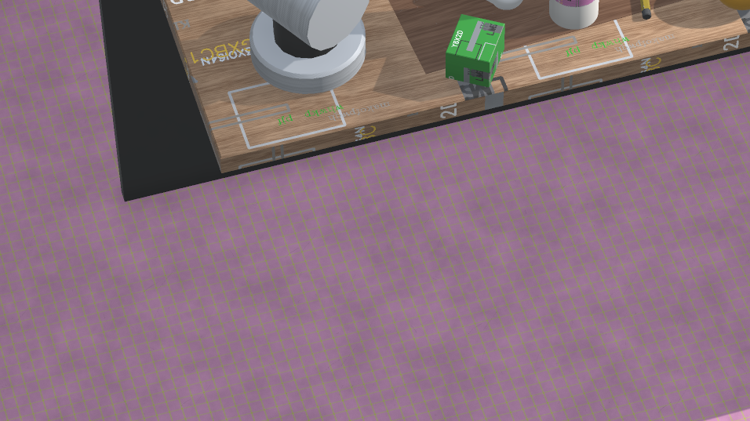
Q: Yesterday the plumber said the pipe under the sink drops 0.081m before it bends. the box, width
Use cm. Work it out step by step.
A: Distance from the camera ≈ 396.2 cm
Endpoints: (449, 44), (501, 56)
Span in pixels = √((501 - 449)² + (56 - 44)²) = 53 px
Focal length ≈ 3340 px
True span = distance from the camera × span in pixels / focal length = 396.2 × 53 / 3340 = 6.3 cm
